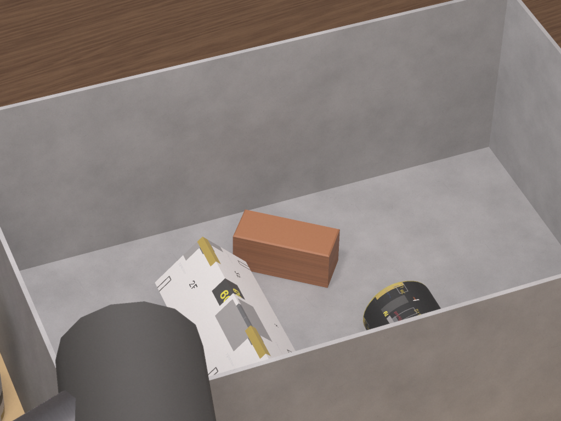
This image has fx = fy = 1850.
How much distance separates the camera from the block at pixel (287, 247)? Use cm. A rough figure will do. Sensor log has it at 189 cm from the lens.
189
